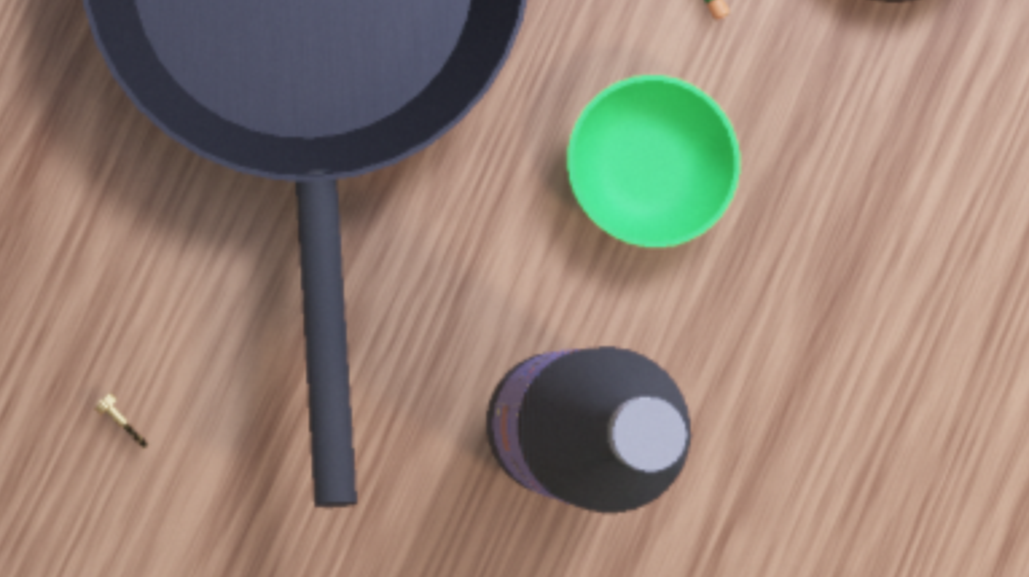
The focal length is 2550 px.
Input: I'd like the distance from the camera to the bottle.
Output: Seen from the camera, the bottle lies at a depth of 112.2 cm.
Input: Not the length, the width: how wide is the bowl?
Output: Width-wise, the bowl comes in at 9.1 cm.
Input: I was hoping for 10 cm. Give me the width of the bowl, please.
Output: For the bowl, the width is 9.1 cm.
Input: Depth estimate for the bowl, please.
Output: The z-distance from the camera to the bowl is 137.4 cm.
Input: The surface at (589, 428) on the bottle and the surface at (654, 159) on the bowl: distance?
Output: Measured in 3D, the distance from the surface at (589, 428) on the bottle to the surface at (654, 159) on the bowl is 28 cm.
